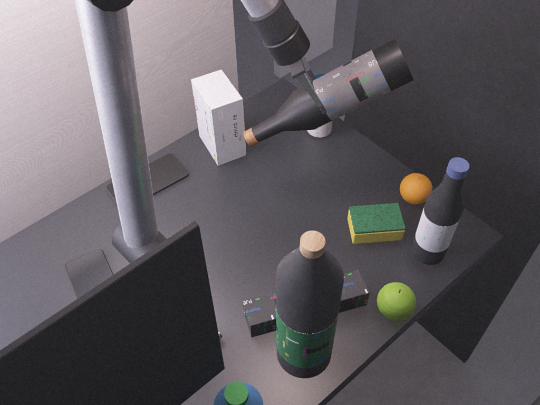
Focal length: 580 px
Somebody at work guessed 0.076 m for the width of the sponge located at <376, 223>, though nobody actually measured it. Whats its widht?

The sponge located at <376, 223>: about 0.068 m.

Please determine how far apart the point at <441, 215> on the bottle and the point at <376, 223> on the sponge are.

About 0.146 m, straight-line.

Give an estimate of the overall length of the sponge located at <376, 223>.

I make the sponge located at <376, 223> about 0.098 m.

